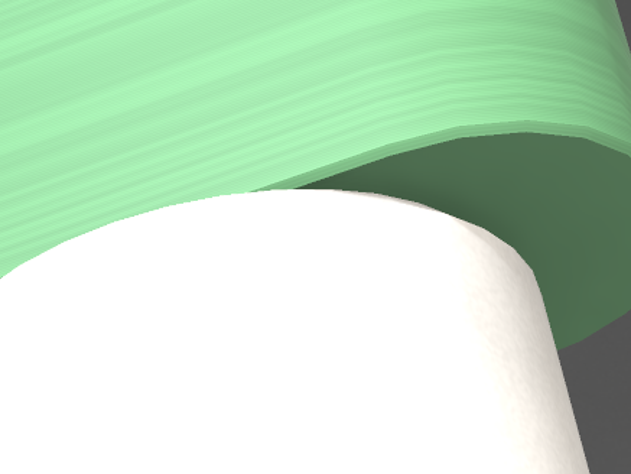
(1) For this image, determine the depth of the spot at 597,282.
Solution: 0.35 m
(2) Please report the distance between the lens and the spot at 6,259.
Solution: 0.32 m
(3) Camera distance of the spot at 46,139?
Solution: 0.33 m
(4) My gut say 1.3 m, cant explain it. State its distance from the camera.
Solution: 0.33 m
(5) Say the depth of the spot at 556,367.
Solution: 0.33 m
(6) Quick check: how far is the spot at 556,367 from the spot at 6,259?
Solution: 0.06 m
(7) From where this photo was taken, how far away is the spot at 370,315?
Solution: 0.31 m
